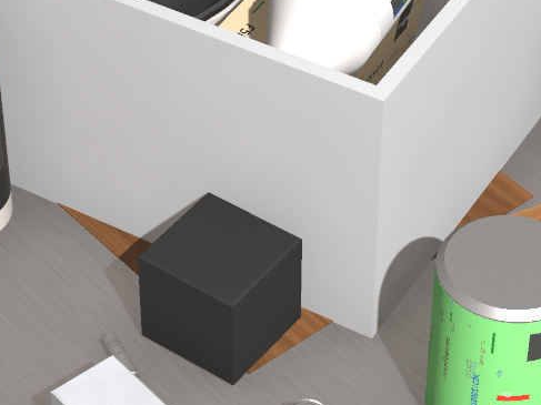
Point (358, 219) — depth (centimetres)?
Around 112.7cm.
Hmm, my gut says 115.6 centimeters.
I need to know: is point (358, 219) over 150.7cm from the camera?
no
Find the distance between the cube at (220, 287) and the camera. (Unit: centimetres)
Estimated at 112cm.
